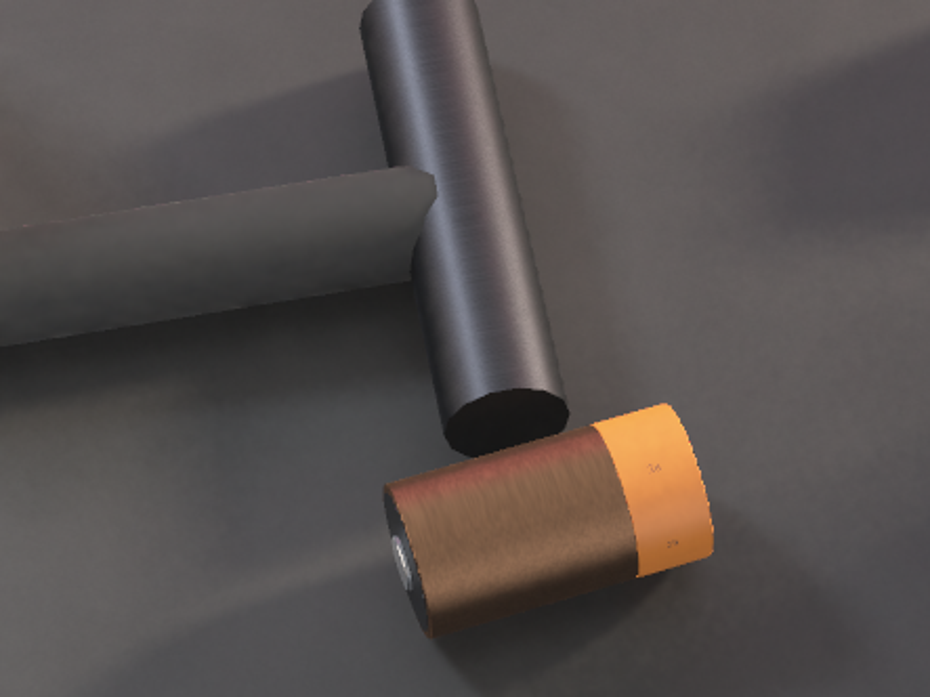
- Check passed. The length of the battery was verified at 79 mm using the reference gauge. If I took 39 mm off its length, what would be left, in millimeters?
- 40 mm
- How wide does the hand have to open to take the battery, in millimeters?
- 40 mm
